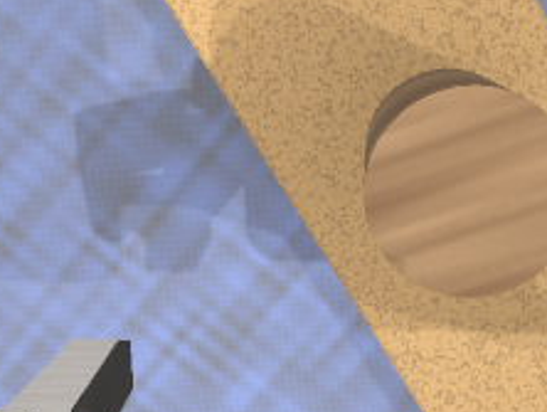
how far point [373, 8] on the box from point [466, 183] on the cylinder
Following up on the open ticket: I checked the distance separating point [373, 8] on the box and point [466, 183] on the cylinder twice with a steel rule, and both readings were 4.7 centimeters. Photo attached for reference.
It comes to 4.7 centimeters.
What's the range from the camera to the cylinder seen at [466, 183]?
The camera is 10.9 centimeters from the cylinder seen at [466, 183].
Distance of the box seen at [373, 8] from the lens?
The camera is 14.2 centimeters from the box seen at [373, 8].
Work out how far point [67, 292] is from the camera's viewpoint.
18.4 centimeters from the camera.
